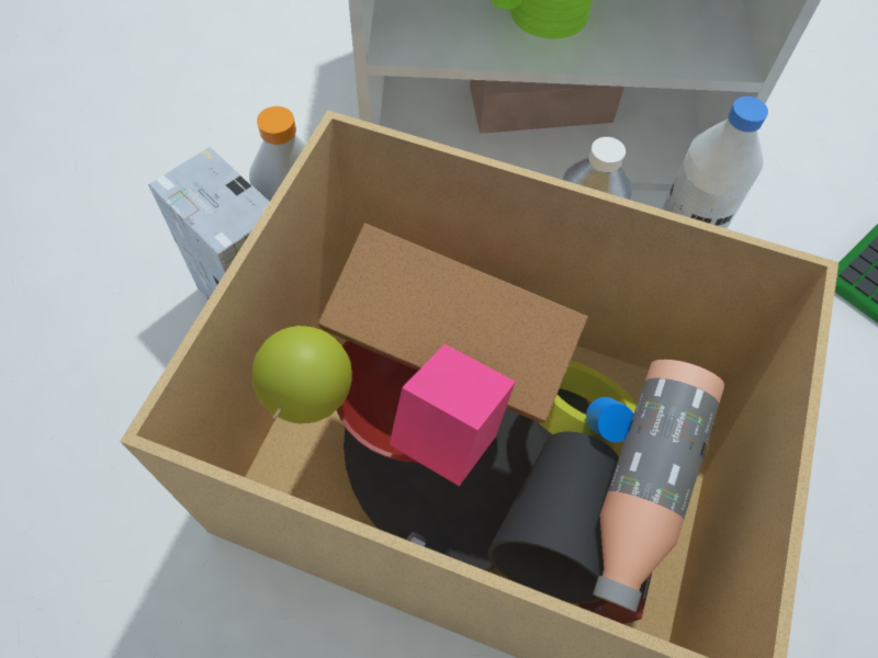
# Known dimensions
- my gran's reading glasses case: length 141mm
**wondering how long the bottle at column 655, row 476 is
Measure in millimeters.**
173mm

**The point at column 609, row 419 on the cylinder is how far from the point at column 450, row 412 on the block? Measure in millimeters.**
162mm

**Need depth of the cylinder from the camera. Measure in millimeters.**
568mm

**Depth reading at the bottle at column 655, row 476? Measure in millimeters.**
507mm

